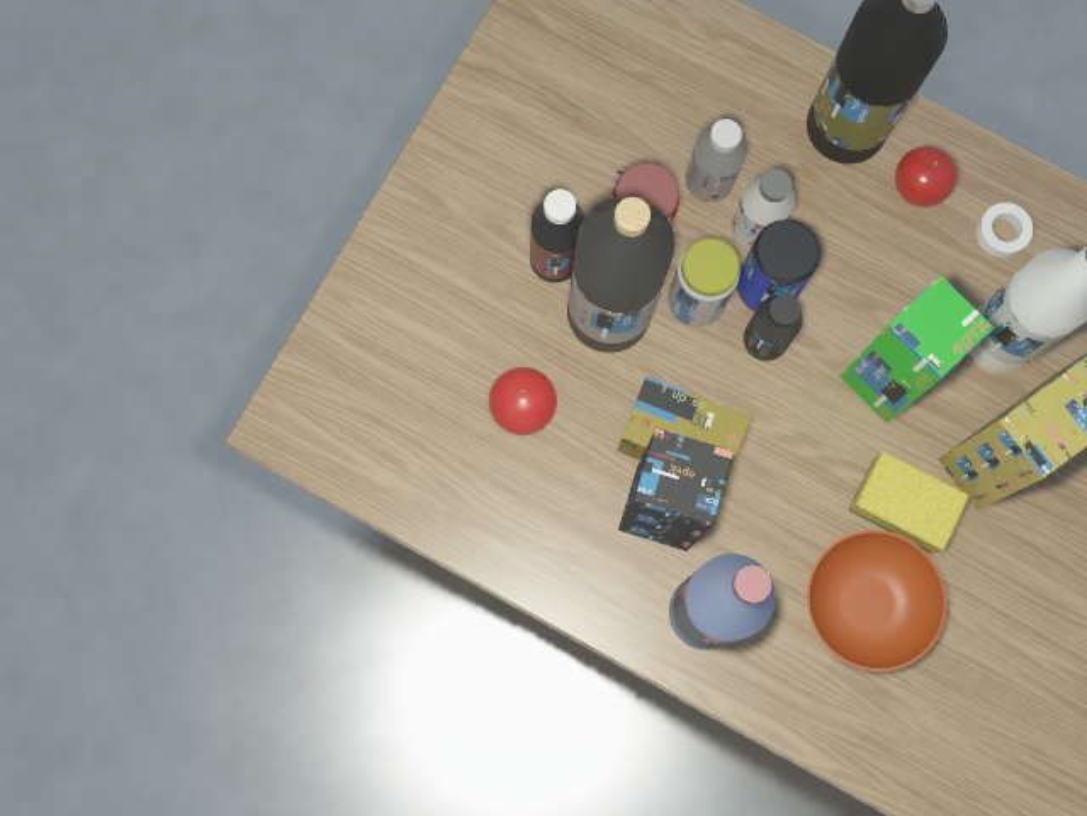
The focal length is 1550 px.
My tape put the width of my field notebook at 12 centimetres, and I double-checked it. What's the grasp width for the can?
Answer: Close to 6 centimetres.
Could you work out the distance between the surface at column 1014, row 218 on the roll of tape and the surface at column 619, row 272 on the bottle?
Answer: About 51 centimetres apart.
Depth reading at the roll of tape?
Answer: 163 centimetres, roughly.
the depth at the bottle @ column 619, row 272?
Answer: Its depth is about 136 centimetres.
